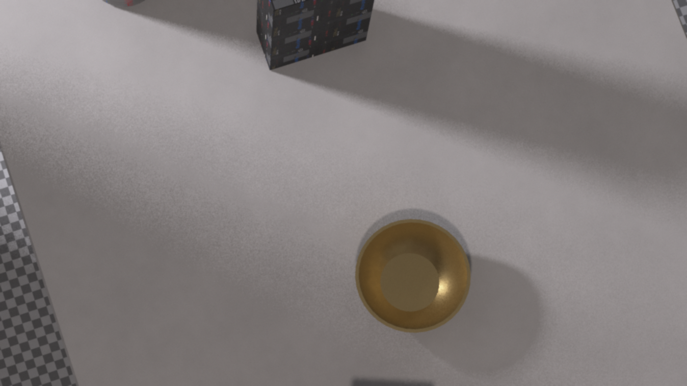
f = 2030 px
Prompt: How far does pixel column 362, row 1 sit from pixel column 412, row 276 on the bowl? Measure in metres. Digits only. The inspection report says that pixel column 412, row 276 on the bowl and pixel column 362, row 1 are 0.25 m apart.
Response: 0.25

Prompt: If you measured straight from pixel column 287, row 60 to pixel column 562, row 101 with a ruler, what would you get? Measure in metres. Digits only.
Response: 0.25

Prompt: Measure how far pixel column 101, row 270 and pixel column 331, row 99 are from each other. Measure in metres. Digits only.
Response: 0.26

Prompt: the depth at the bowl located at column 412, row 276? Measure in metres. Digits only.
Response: 1.79

